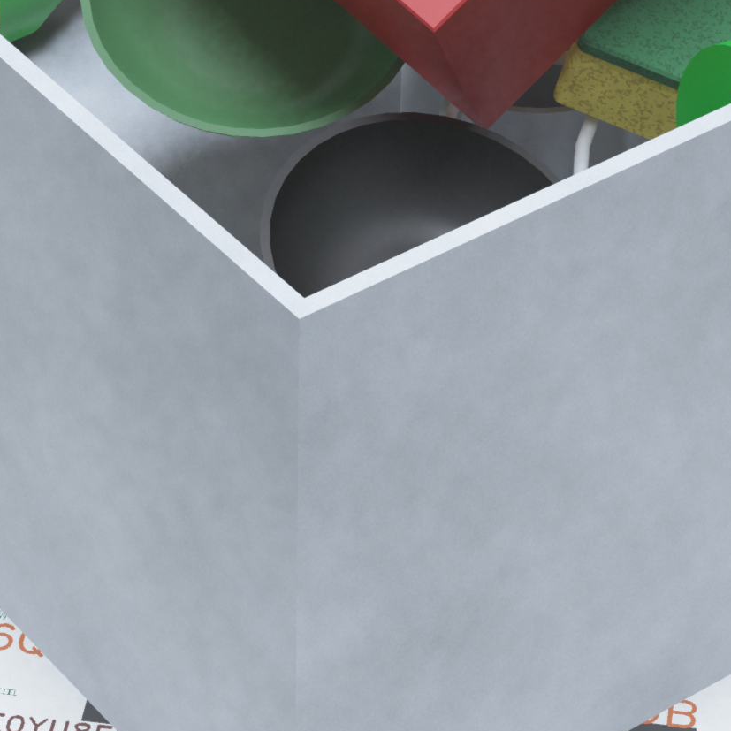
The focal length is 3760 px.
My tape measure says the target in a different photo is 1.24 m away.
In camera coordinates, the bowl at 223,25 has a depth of 1.249 m.
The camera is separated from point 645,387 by 1.039 m.
